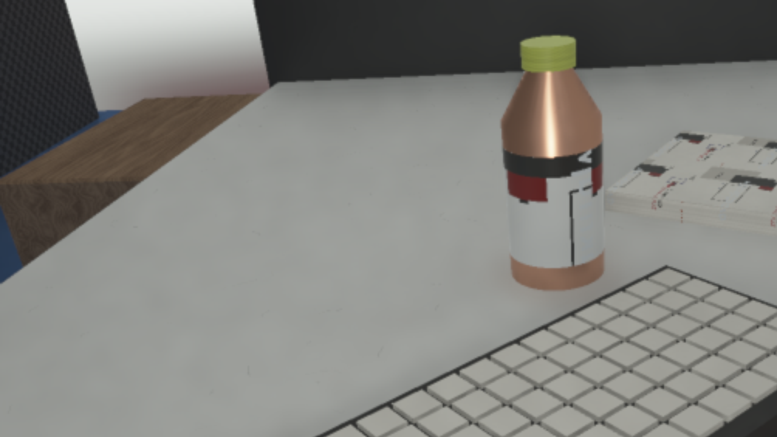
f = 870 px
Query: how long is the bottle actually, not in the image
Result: 143 millimetres
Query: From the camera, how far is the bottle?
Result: 480 millimetres
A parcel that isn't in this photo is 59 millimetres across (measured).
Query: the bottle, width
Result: 56 millimetres
